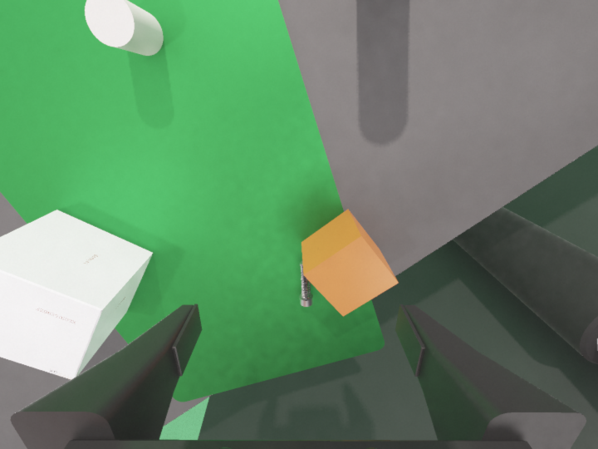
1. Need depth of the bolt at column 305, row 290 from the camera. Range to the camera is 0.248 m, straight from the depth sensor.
0.248 m
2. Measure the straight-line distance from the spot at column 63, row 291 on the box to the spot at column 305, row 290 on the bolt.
0.168 m
